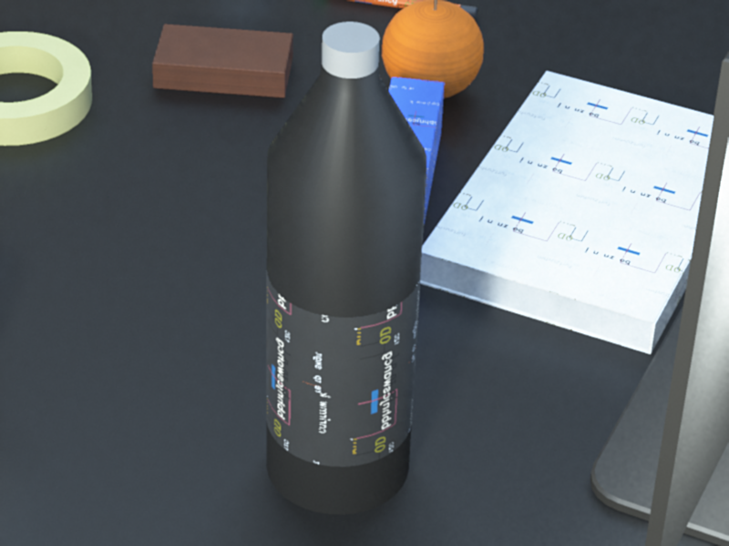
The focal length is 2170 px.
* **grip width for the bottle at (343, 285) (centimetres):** 8.6
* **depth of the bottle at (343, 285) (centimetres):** 119.1
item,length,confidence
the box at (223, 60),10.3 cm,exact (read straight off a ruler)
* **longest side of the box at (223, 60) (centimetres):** 10.3
